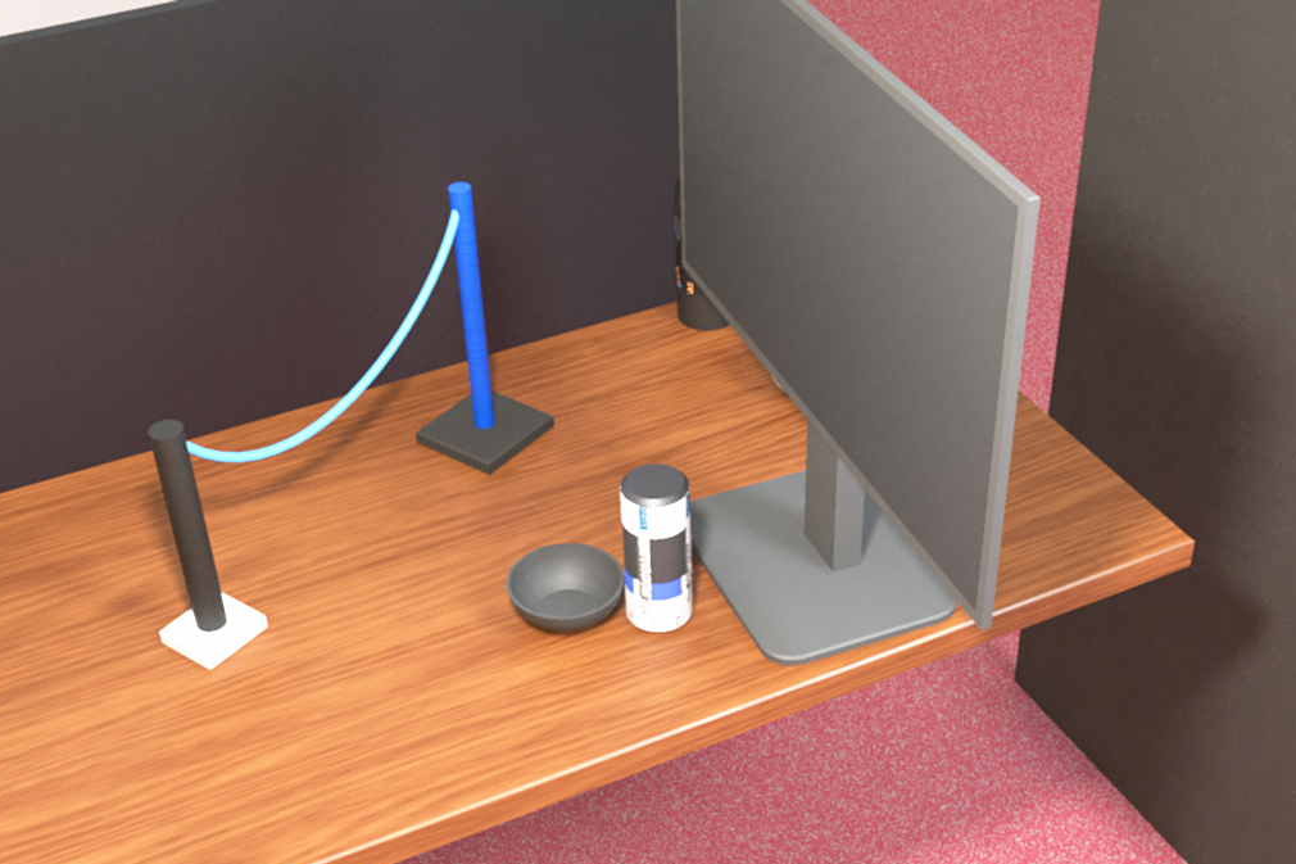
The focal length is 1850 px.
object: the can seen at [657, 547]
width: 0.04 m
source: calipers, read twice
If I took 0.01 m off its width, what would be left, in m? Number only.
0.03
